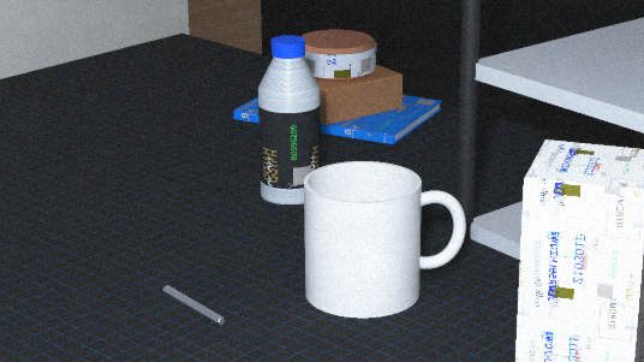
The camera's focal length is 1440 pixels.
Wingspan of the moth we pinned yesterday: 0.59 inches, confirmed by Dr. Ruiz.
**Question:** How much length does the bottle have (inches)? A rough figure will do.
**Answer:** around 6 inches

